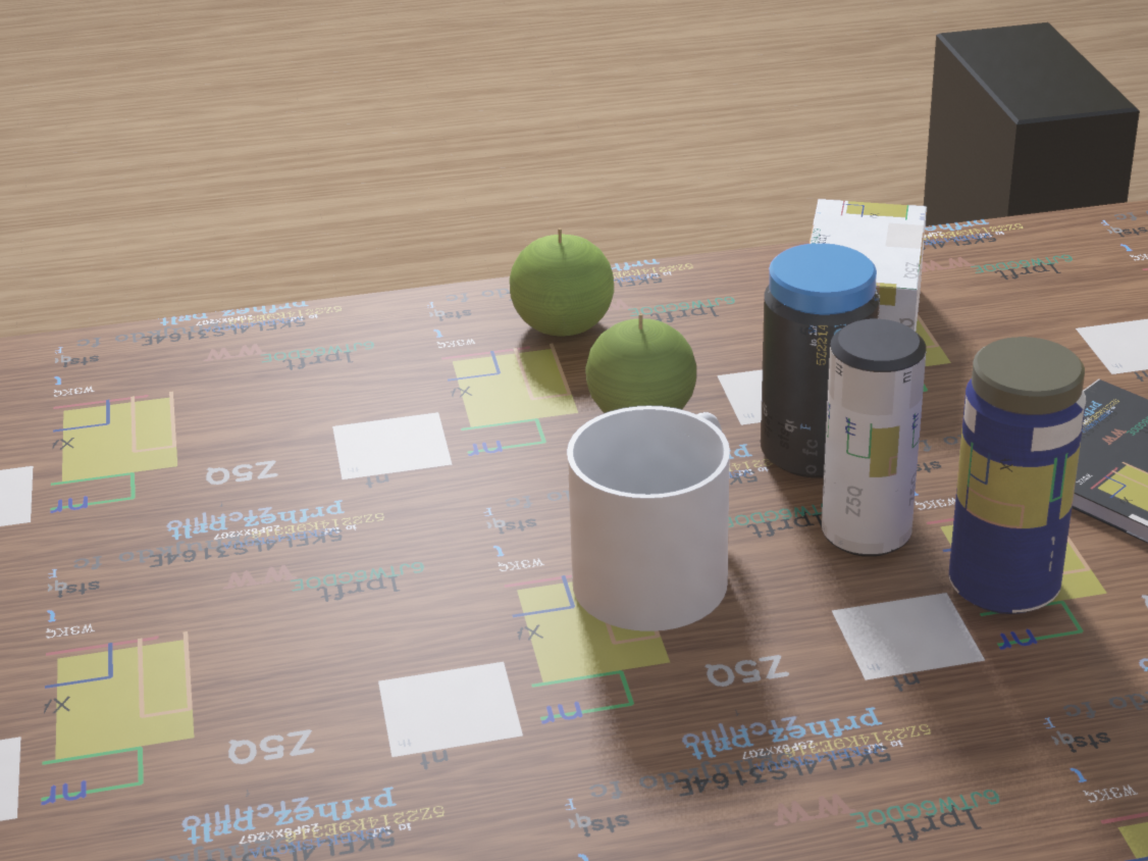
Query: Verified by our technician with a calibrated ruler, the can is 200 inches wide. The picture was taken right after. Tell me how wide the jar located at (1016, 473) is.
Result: 2.4 inches.
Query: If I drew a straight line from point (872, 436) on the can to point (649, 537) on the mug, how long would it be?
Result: 5.5 inches.
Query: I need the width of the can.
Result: About 2 inches, going by the photo. Is 200 inches a typo?
